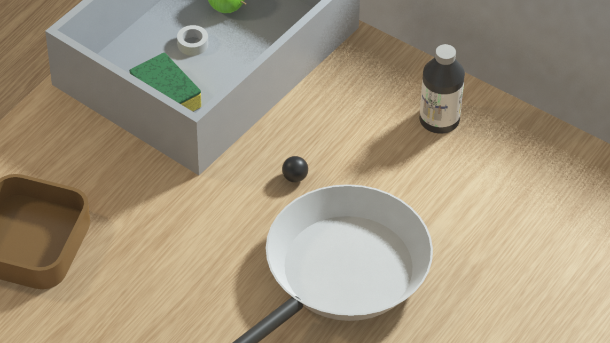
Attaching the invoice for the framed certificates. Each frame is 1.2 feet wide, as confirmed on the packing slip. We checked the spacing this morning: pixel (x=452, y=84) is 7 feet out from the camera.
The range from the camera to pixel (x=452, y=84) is 7 feet.
